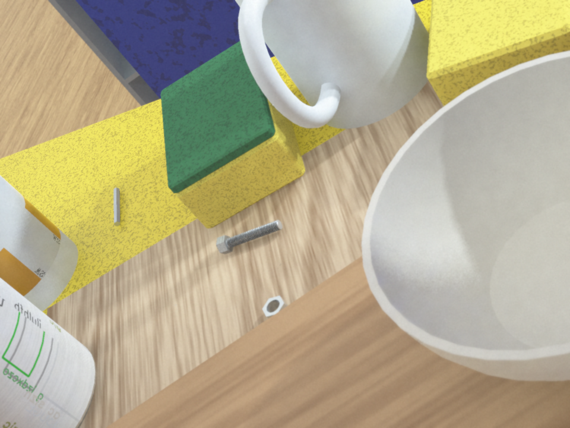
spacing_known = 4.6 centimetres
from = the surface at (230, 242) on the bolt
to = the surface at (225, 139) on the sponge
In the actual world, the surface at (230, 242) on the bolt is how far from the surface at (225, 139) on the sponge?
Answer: 4.6 centimetres.
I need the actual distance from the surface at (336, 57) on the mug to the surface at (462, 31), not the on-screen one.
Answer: 5.5 centimetres.
